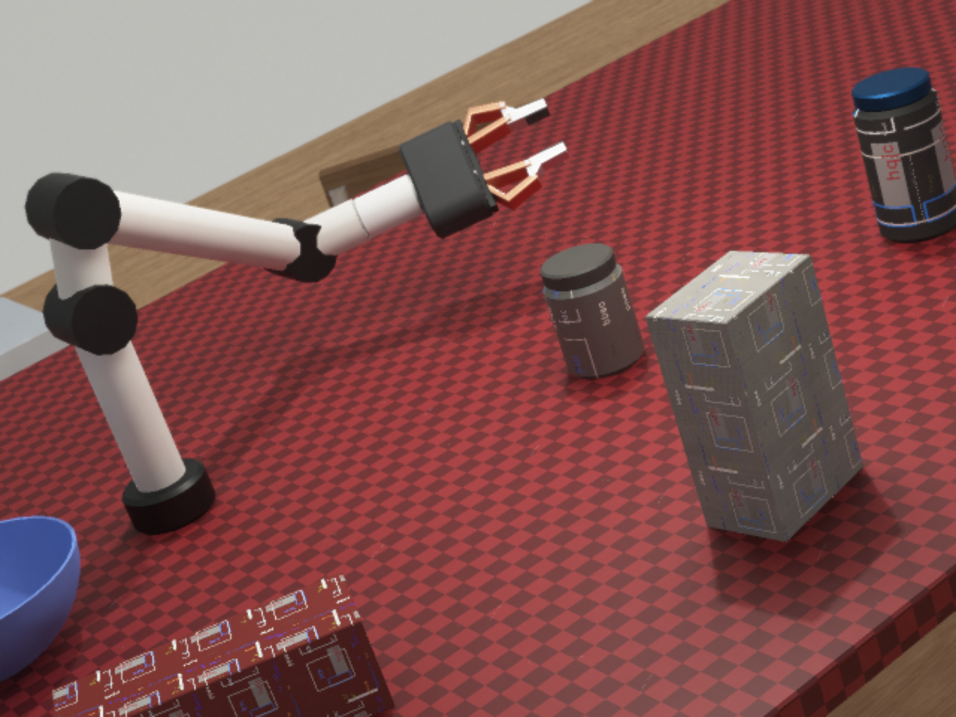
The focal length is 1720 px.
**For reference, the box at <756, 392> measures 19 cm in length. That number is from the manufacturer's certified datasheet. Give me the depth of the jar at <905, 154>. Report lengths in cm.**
145.3 cm

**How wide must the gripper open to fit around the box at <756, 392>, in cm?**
11.6 cm

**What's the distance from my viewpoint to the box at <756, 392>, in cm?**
109.5 cm

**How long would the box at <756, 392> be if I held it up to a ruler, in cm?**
19 cm

